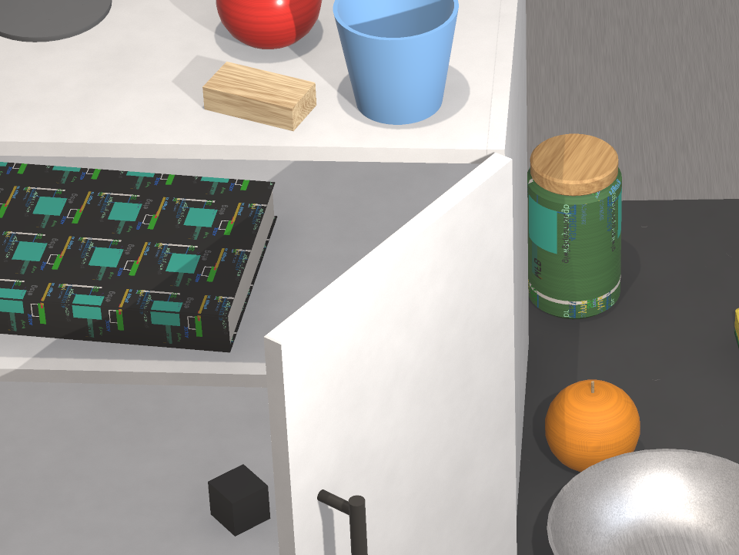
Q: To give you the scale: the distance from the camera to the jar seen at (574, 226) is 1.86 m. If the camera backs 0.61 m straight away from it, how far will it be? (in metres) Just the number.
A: 2.47
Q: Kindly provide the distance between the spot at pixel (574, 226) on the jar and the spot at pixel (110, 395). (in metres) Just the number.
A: 0.29
